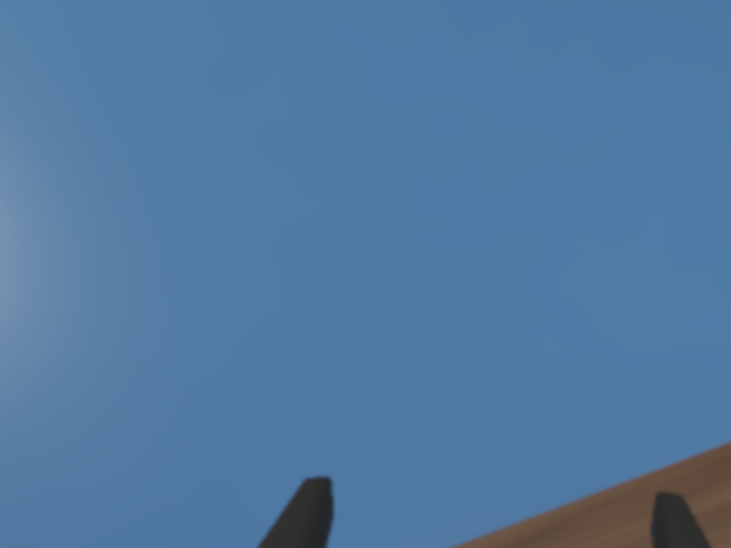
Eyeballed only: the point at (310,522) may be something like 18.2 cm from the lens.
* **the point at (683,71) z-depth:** 36 cm.
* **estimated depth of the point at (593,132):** 34.8 cm.
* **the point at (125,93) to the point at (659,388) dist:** 24 cm.
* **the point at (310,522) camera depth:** 14.3 cm.
